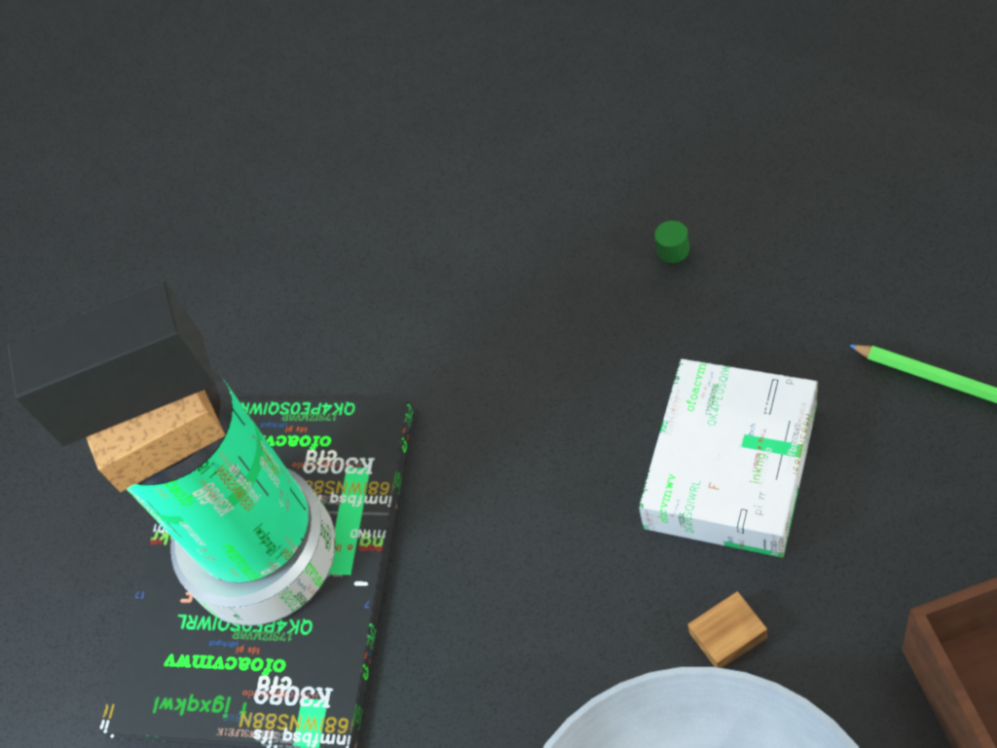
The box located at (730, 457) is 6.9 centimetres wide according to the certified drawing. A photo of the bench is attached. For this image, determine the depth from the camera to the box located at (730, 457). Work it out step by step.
Actual span = 6.9 cm, as given
Edge pixels: (659, 439), (801, 470)
Apparent span = sqrt((801 - 659)**2 + (470 - 439)**2) = 145 px
Focal length ~ 1300 px
Depth = focal length * actual span / apparent span = 1300 * 6.9 / 145 = 61.9 cm
